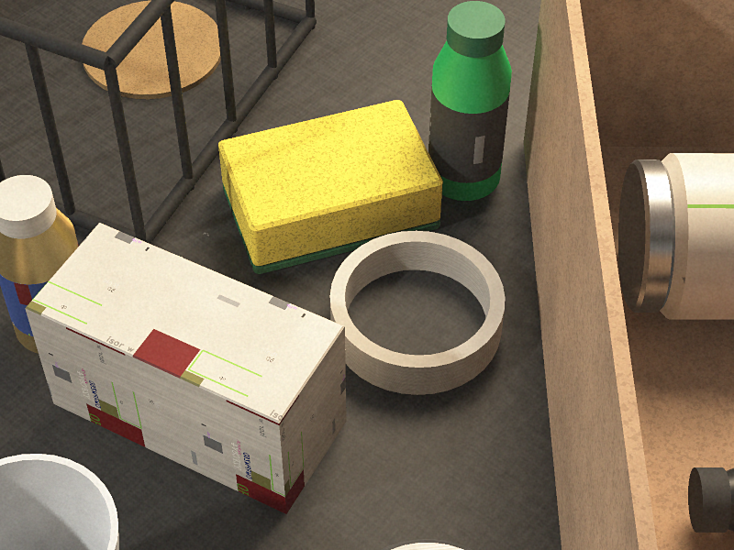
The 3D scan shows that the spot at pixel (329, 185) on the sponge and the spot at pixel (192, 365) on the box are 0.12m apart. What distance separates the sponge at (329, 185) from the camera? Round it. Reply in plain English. Depth: 0.55m.
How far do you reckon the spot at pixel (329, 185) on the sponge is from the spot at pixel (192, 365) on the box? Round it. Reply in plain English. 0.12m
